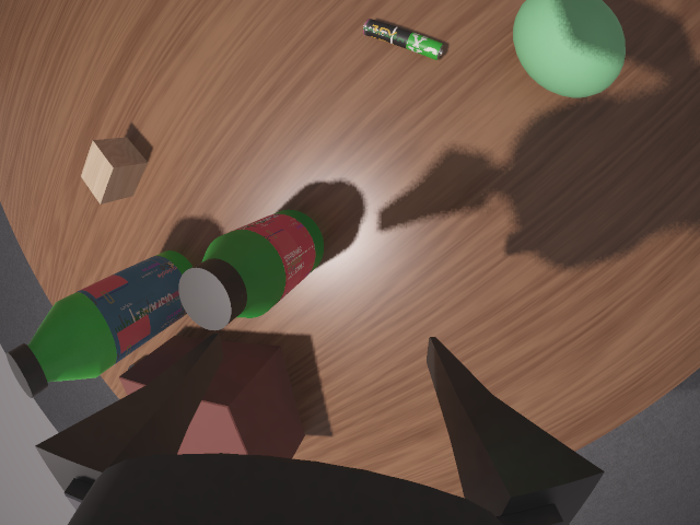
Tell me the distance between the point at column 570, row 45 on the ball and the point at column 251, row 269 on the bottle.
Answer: 0.169 m
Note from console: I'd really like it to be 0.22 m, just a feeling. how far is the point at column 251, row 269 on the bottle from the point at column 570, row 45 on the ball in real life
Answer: 0.169 m
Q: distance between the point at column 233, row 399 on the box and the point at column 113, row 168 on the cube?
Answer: 0.184 m
